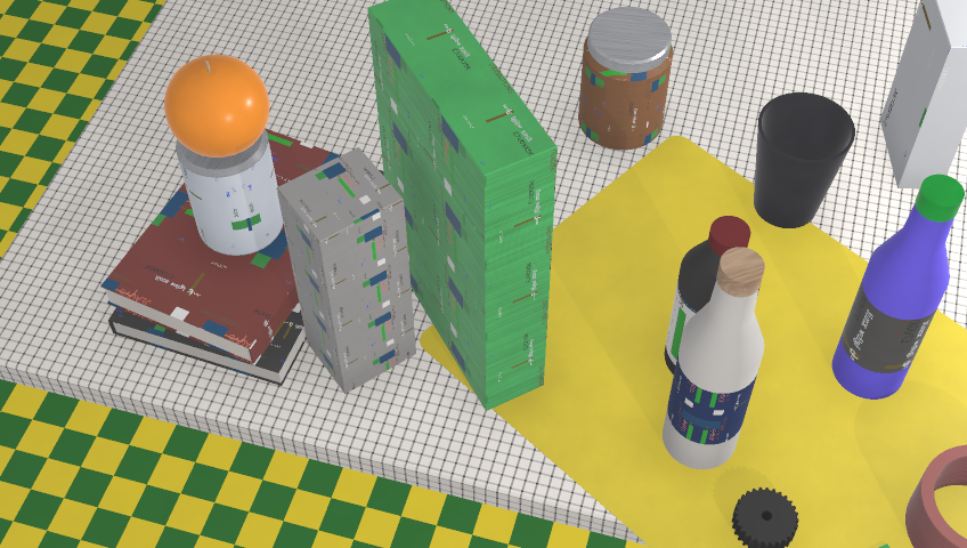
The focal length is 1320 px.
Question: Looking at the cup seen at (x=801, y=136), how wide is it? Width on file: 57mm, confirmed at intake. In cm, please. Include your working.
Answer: Actual size = 5.7 cm (your figure)
Answer: 5.7 cm
